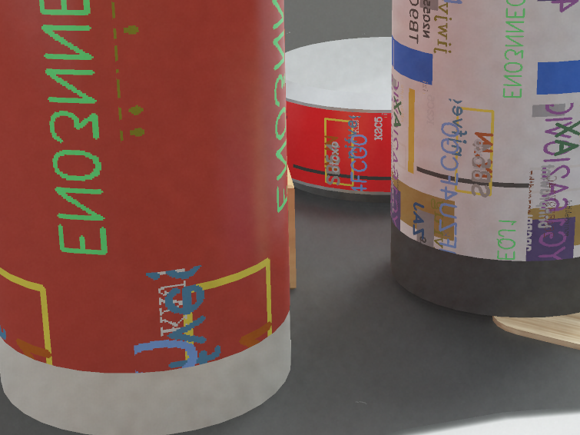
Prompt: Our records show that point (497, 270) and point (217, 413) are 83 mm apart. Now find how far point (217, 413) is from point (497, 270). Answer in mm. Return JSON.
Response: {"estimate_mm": 83}

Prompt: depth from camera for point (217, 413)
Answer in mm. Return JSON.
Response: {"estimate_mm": 278}

